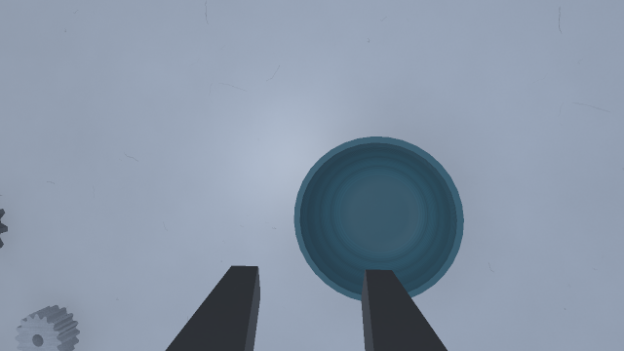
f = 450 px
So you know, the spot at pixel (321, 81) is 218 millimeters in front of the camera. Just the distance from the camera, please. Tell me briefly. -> 218 millimeters, as you mentioned.
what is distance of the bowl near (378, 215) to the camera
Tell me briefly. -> The depth is 213 millimeters.
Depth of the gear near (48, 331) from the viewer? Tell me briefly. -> That's 243 millimeters.
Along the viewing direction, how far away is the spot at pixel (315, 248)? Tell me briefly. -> Depth: 205 millimeters.
